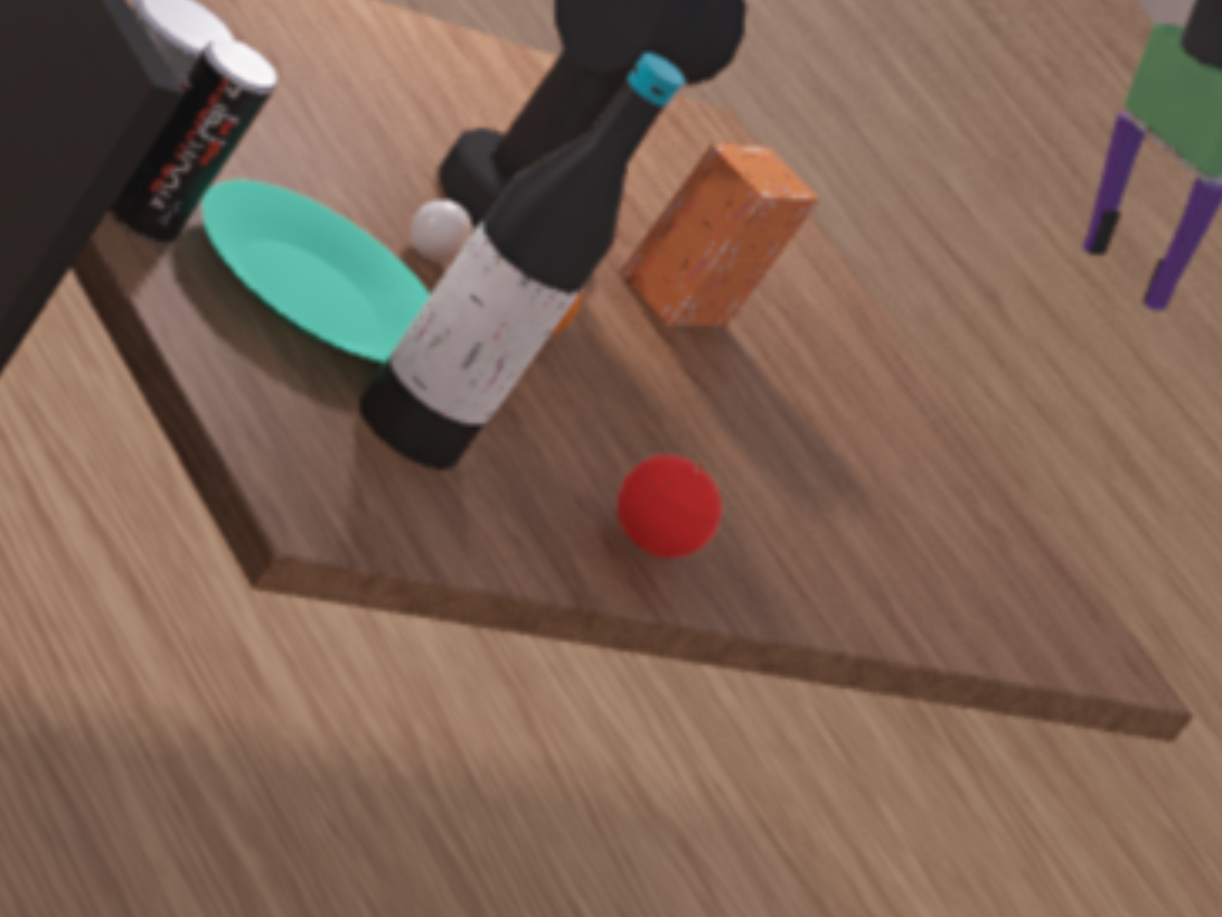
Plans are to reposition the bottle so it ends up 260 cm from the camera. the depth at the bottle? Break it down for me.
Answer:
True size ≈ 30.7 cm
Endpoints: (397, 448), (666, 63)
Size in the image = sqrt((666 - 397)^2 + (448 - 63)^2) = 470 px
Focal length ≈ 3880 px
Distance = focal length * true size / size in the image = 3880 * 30.7 / 470 = 253.4 cm
